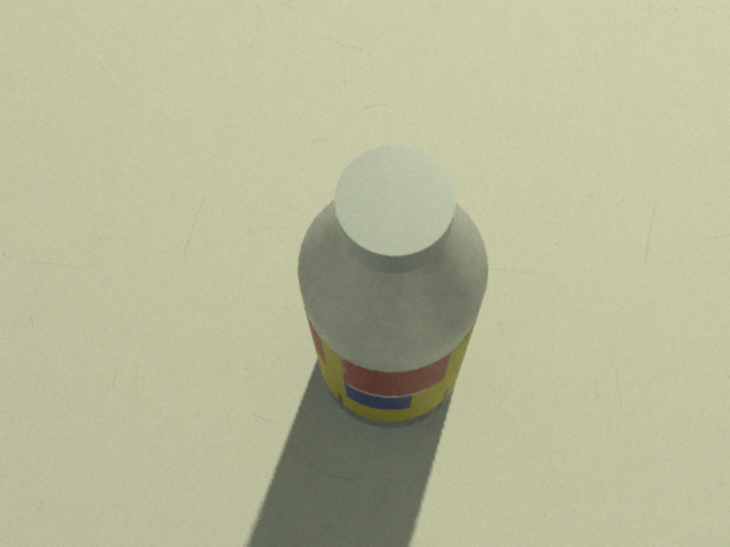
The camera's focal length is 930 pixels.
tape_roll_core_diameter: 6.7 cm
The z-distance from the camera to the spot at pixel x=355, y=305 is 25.6 cm.
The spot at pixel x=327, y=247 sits 25.7 cm from the camera.
